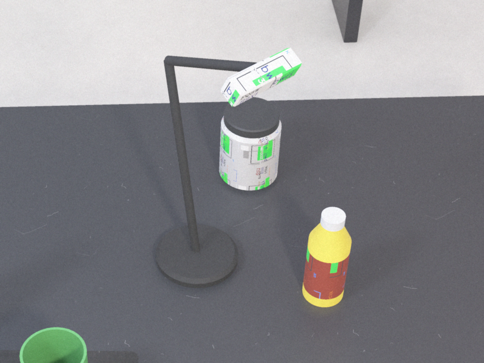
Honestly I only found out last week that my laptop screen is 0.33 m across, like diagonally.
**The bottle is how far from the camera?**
Roughly 1.32 m.

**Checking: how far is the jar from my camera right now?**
Roughly 1.47 m.

